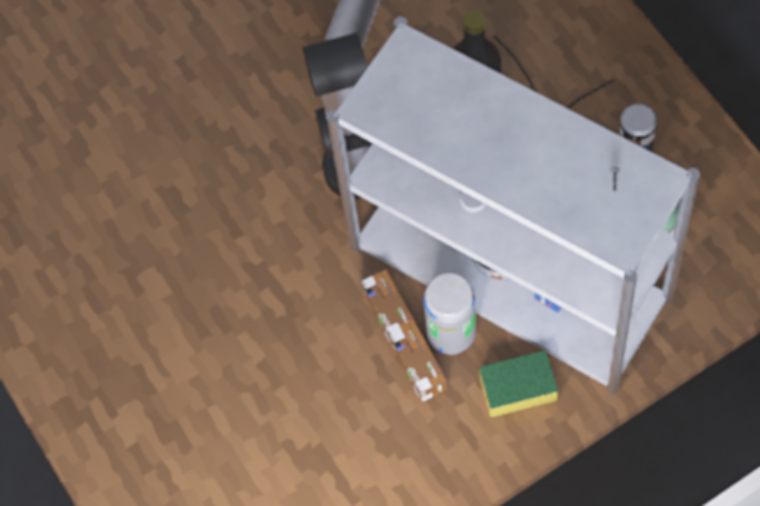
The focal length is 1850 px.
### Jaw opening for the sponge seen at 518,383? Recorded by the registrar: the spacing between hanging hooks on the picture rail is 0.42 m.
0.07 m

